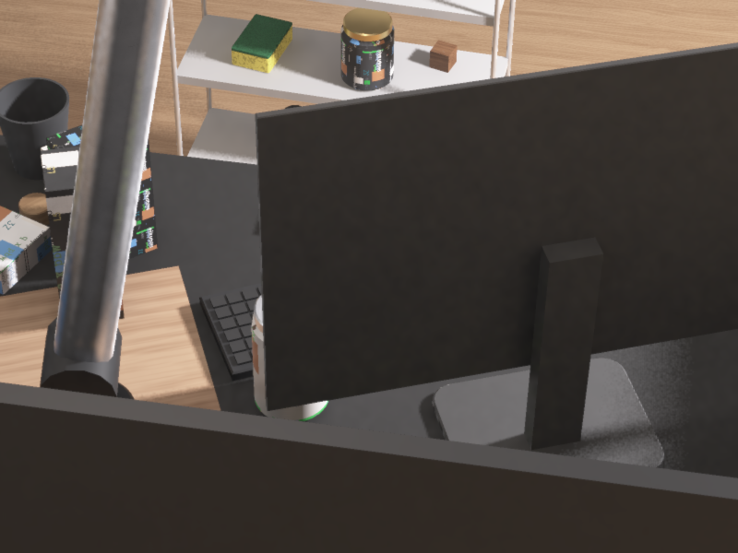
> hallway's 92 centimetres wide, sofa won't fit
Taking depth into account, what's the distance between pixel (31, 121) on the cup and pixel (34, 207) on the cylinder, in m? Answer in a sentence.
My estimate is 0.15 m.
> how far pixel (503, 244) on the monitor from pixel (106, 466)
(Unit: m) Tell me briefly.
roughly 0.57 m
